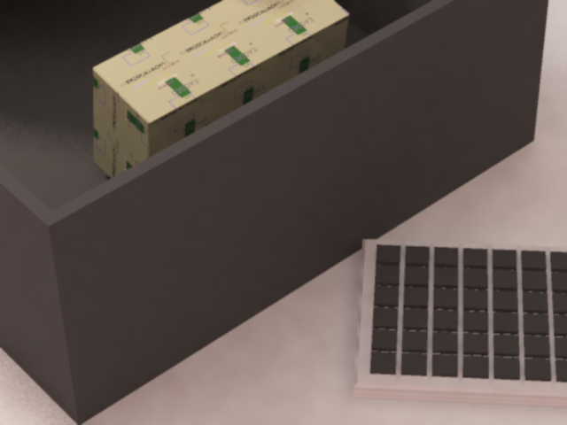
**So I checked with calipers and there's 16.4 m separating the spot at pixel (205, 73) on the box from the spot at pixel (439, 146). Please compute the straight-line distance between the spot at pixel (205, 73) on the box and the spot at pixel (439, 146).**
That 16.4 m doesn't fit this picture. I'd estimate 16.4 centimetres.

